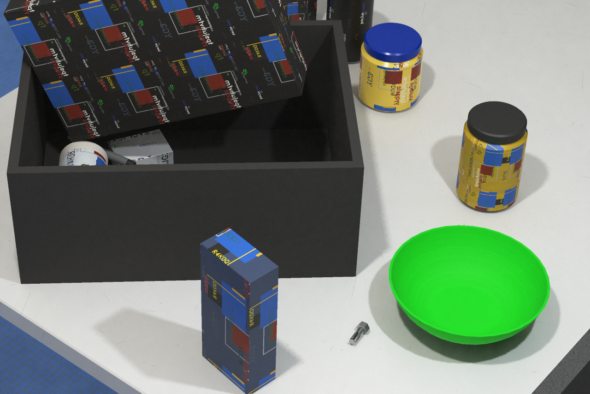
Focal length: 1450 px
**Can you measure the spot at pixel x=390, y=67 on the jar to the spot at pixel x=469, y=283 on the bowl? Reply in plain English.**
Taking depth into account, the spot at pixel x=390, y=67 on the jar and the spot at pixel x=469, y=283 on the bowl are 0.36 m apart.

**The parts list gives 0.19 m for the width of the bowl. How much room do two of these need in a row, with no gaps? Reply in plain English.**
It works out to 0.38 m.

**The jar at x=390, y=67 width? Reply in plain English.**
Width-wise, the jar at x=390, y=67 comes in at 0.09 m.

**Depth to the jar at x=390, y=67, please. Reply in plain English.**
In camera coordinates, the jar at x=390, y=67 has a depth of 2 m.

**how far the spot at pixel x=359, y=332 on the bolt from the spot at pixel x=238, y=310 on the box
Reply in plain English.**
The vector from the spot at pixel x=359, y=332 on the bolt to the spot at pixel x=238, y=310 on the box has a length of 0.2 m.

